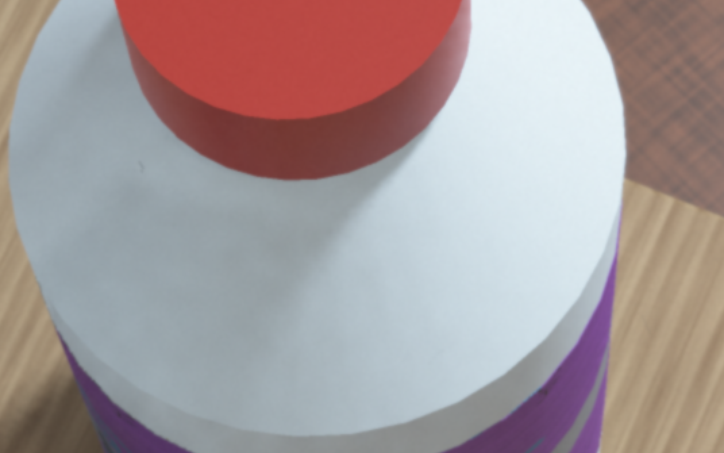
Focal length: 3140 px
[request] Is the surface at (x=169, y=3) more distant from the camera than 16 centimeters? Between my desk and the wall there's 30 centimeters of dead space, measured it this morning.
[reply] yes
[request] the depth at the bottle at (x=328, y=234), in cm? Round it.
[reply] 27
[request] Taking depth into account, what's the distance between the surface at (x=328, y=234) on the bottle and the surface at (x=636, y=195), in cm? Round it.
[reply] 12
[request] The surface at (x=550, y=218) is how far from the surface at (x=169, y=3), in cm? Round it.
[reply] 5
